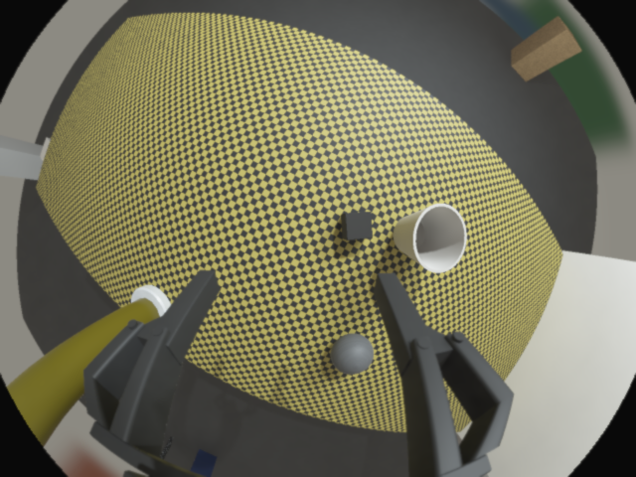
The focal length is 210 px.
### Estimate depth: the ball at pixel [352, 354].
Approx. 249 mm

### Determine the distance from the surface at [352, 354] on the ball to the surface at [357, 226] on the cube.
Approx. 166 mm

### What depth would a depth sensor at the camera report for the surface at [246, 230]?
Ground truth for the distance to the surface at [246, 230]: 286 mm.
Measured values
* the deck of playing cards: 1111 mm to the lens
286 mm

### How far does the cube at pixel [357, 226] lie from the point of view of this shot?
Approx. 261 mm

